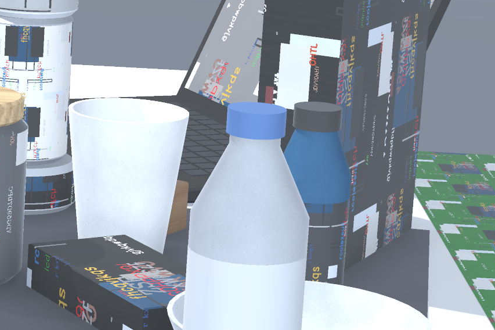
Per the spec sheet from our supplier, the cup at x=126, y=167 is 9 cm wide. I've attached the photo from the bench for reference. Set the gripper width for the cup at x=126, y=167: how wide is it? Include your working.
Real span ≈ 9.0 cm (from the question)
So the width is 9.0 cm.
